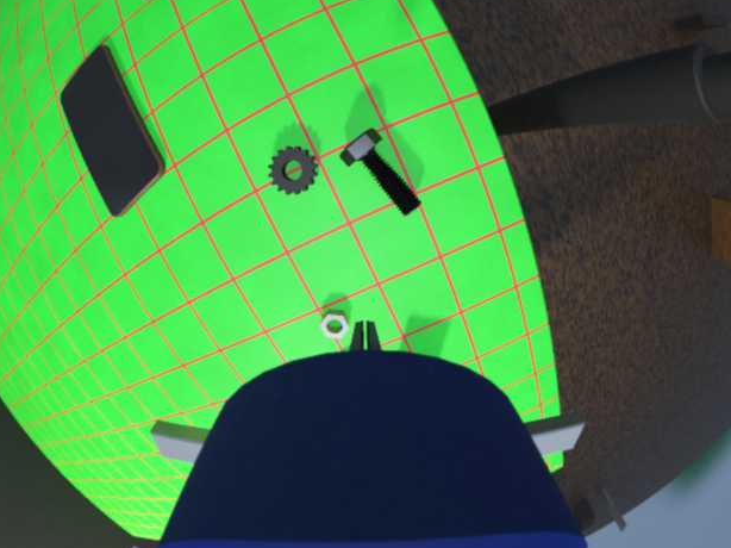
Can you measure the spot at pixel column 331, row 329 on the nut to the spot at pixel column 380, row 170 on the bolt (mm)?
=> 123
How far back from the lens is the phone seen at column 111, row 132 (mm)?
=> 186
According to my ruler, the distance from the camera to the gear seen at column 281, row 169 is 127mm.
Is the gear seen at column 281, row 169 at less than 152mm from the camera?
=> Yes.
